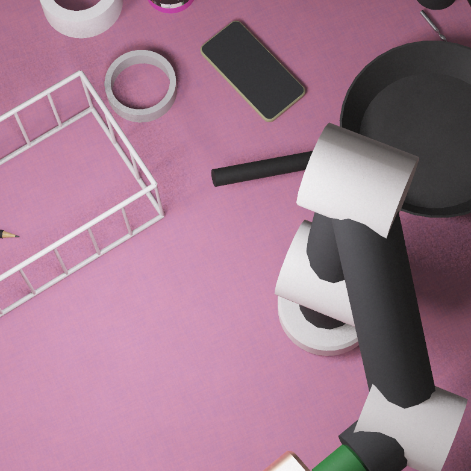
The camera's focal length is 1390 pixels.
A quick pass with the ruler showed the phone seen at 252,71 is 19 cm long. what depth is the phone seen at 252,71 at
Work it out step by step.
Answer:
True size = 19.0 cm (your figure)
Opposite edges: (217, 33), (288, 108)
Size in the image = sqrt((288 - 217)^2 + (108 - 33)^2) = 103 px
Distance = focal length * true size / size in the image = 1390 * 19.0 / 103 = 256.4 cm
